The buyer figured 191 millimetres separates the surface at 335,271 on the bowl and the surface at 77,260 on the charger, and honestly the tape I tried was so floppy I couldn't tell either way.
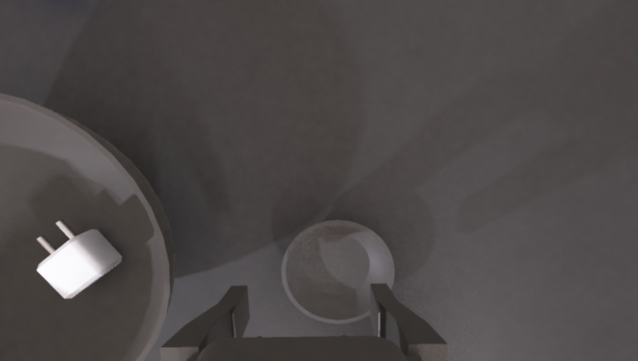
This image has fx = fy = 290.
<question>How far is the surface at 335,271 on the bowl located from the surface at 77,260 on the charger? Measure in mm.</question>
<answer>About 167 millimetres.</answer>
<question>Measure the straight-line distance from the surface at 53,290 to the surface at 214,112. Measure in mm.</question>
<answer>I get 176 millimetres.</answer>
